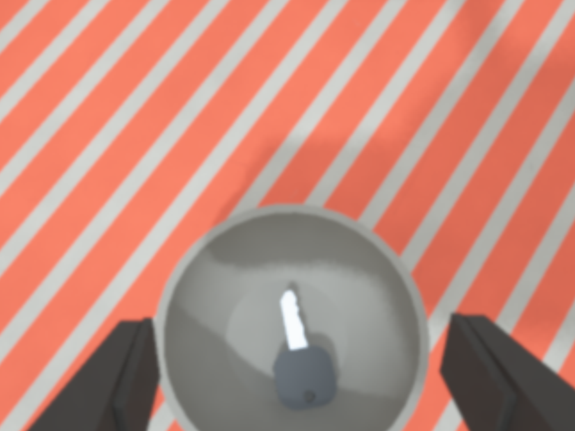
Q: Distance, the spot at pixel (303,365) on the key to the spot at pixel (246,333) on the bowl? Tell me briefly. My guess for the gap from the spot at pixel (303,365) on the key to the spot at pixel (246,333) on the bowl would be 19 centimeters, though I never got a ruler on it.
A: About 2.4 centimeters, straight-line.
